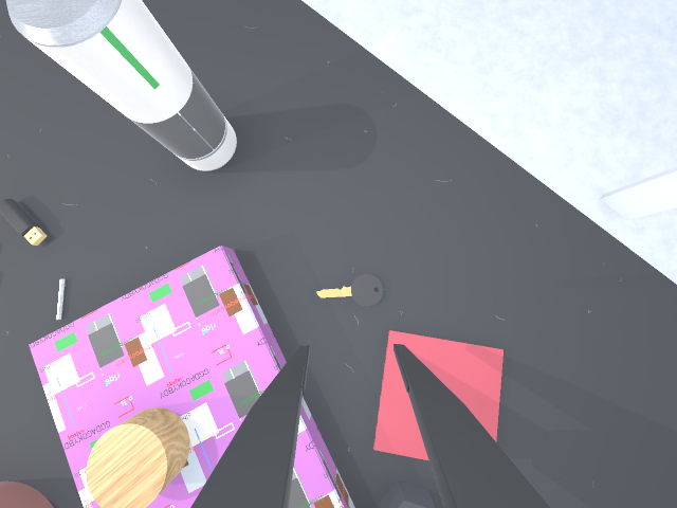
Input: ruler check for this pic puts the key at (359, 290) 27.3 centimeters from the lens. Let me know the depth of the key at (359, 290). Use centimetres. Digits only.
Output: 27.3
